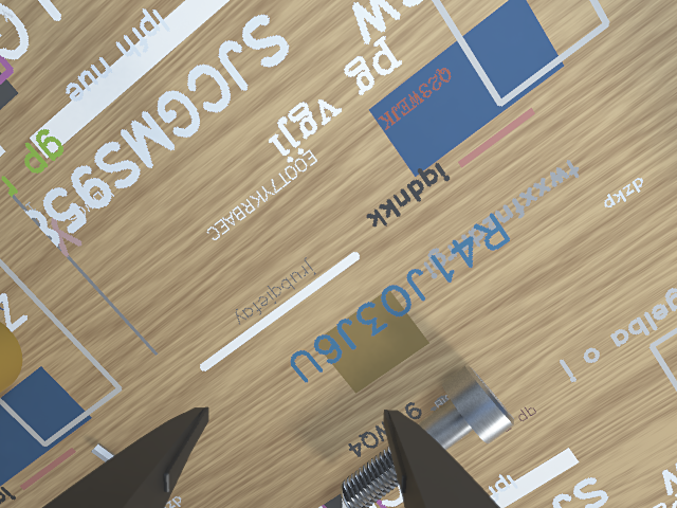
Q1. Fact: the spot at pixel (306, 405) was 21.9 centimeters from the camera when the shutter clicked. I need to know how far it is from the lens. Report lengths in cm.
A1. The camera is 21.9 centimeters from the spot at pixel (306, 405).

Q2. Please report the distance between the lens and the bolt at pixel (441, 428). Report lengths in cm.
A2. It's 19.3 centimeters away.

